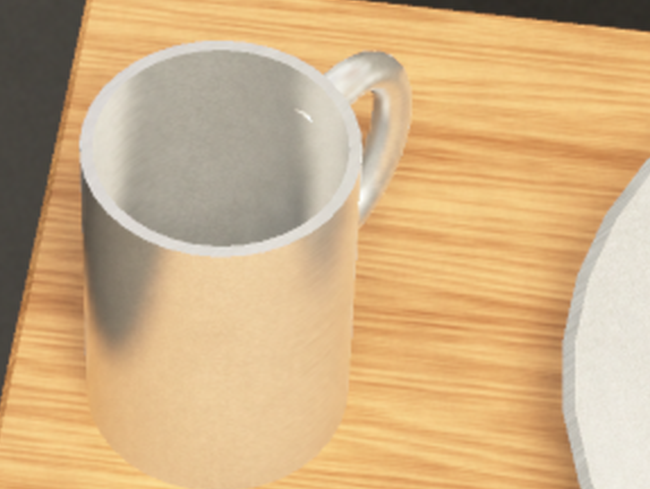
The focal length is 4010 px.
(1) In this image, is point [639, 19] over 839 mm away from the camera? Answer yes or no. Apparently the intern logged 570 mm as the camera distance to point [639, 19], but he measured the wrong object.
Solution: Yes
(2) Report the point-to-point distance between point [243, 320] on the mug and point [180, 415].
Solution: 42 mm
